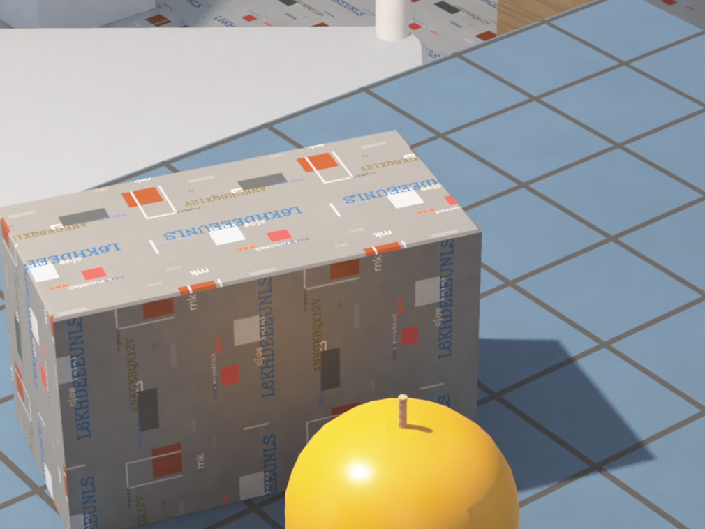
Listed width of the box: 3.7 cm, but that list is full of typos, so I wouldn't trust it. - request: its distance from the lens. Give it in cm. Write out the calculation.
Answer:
Physical span ~ 10.7 cm
Endpoints: (217, 164), (281, 491)
Apparent span = sqrt((281 - 217)**2 + (491 - 164)**2) = 333 px
Focal length ~ 2380 px
Distance from the camera = focal length * physical span / apparent span = 2380 * 10.7 / 333 = 76.5 cm
